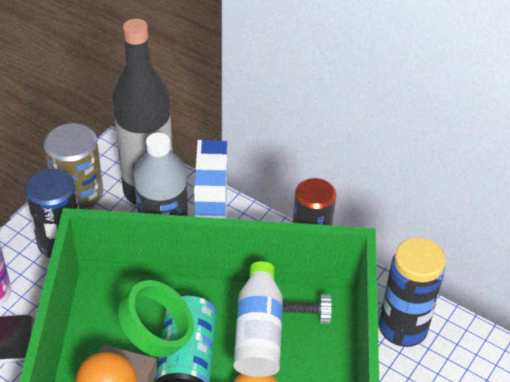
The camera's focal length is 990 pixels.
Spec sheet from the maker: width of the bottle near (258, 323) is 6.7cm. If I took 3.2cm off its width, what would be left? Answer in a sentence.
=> Going by the figure you gave, it's 3.5cm.
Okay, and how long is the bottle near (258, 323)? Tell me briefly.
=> 18.3cm.
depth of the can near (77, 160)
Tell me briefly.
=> 177.2cm.
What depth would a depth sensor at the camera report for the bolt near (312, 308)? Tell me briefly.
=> Depth: 167.2cm.
